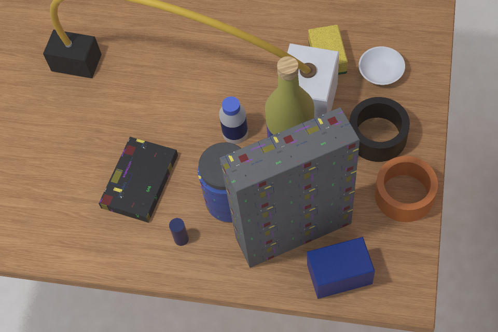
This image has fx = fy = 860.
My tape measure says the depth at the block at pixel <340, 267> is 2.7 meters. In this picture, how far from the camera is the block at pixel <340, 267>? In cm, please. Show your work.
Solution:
Distance from the camera ≈ 270.0 cm (given)
No estimate is needed, so the answer is 270.0 cm.
